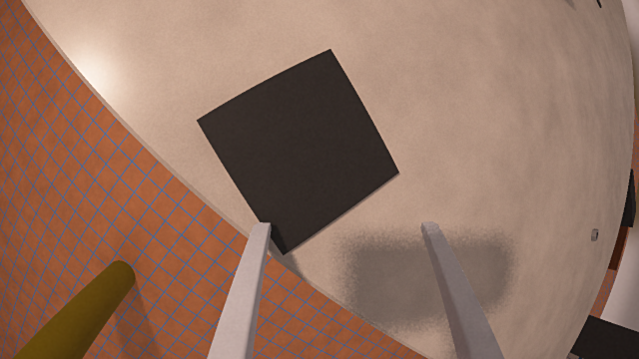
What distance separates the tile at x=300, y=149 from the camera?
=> About 10.1 centimeters
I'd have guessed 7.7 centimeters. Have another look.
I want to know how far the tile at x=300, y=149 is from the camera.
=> About 10.1 centimeters
